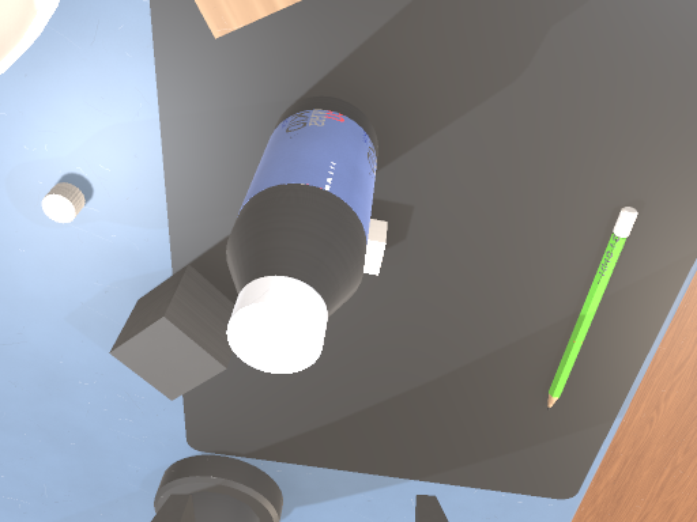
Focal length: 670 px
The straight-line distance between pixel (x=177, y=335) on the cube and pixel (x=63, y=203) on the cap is 87 millimeters.
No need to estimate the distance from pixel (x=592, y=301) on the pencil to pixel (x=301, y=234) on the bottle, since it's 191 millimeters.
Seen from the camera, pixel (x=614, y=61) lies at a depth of 277 millimeters.
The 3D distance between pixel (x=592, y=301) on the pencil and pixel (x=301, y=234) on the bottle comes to 191 millimeters.
